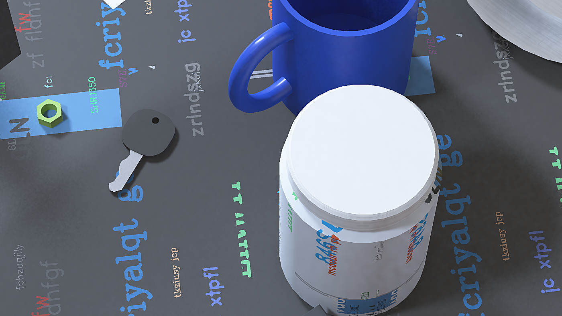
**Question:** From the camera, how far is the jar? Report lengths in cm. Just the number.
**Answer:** 74.9

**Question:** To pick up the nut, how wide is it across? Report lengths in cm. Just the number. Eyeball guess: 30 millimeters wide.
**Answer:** 1.3

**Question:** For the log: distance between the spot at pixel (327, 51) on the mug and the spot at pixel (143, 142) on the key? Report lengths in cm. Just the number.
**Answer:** 12.6

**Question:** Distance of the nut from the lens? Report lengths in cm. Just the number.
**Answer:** 90.3

